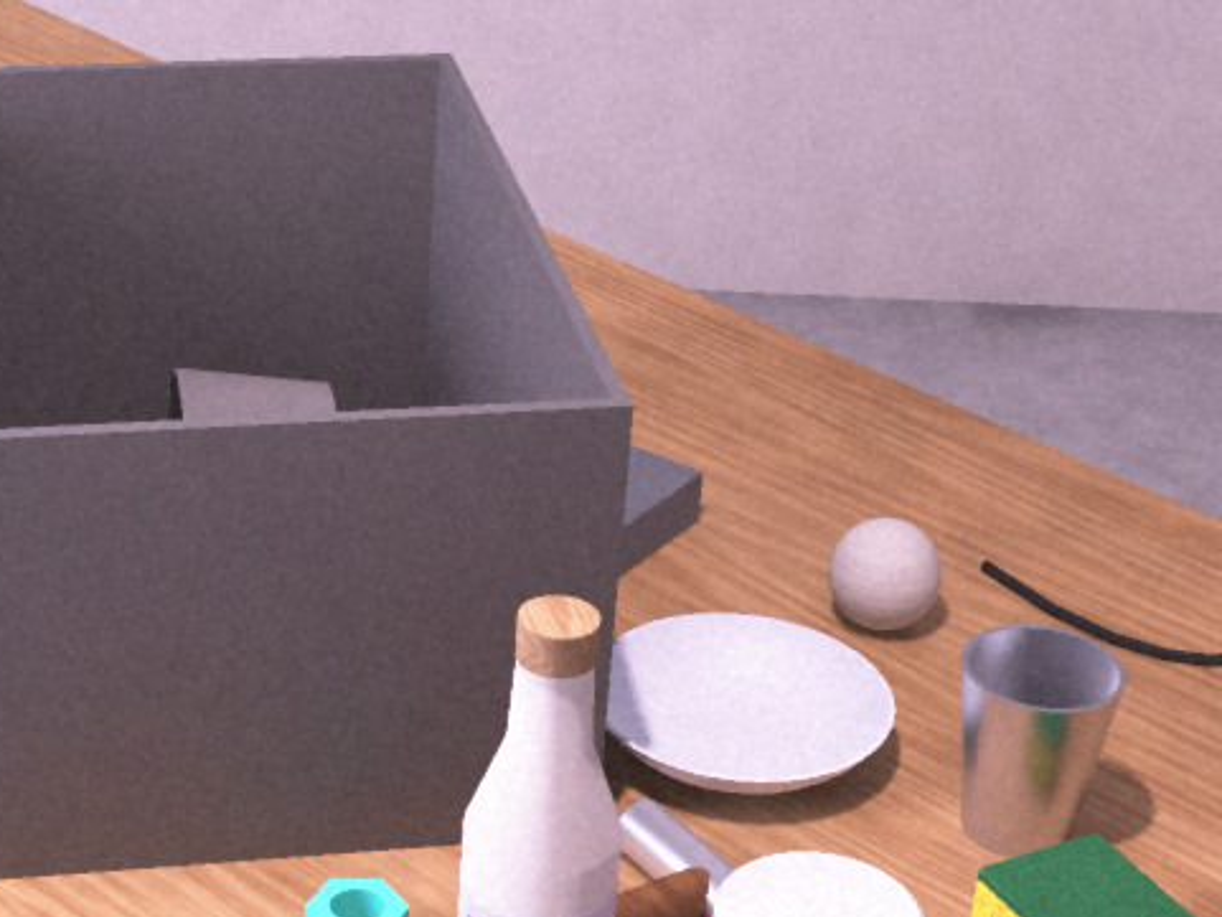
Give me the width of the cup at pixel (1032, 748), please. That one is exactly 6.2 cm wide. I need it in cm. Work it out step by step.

Real span ~ 6.2 cm (your figure)
Answer: 6.2 cm
